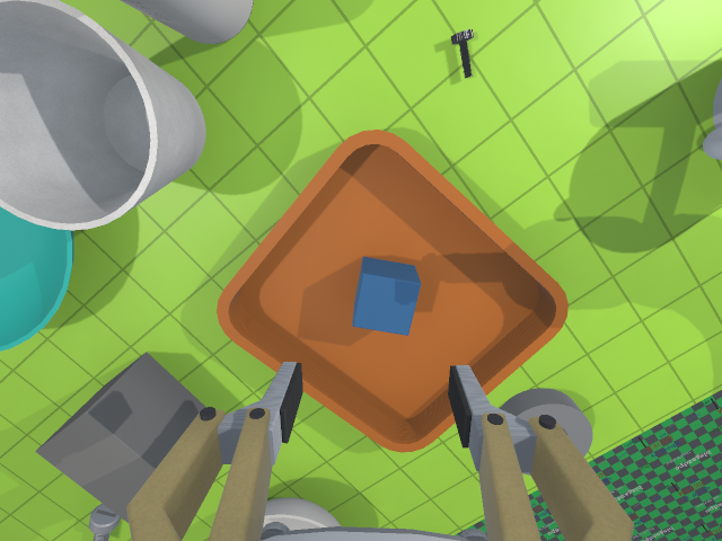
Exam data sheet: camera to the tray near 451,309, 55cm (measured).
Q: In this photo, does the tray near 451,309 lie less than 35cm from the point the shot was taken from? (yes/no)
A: no
